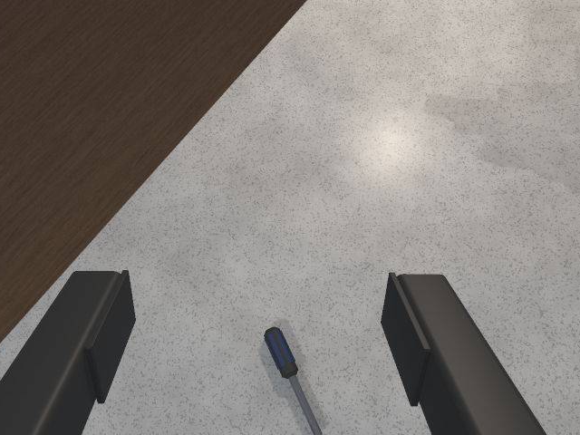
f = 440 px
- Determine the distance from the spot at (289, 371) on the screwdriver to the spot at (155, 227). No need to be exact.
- 20 cm
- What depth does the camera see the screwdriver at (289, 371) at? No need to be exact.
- 37 cm
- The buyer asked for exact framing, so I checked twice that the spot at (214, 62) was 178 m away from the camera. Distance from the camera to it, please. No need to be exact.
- It looks closer to 178 cm, so I'd double-check that 178 m.
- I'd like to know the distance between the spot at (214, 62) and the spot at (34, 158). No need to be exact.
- 79 cm
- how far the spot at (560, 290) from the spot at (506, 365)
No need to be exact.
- 8 cm
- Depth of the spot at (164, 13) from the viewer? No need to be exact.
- 192 cm
